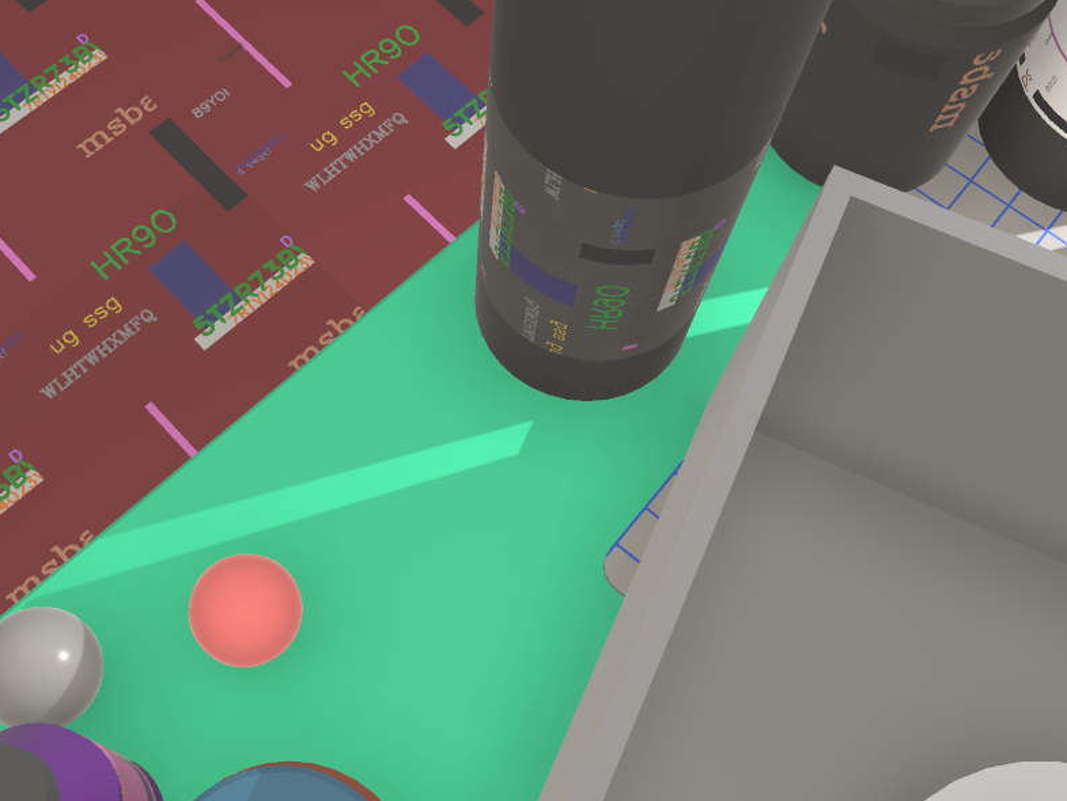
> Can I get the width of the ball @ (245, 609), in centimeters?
3.8
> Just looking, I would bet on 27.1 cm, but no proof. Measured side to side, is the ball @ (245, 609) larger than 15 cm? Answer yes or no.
No
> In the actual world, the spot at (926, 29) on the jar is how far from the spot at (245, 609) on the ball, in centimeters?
30.5
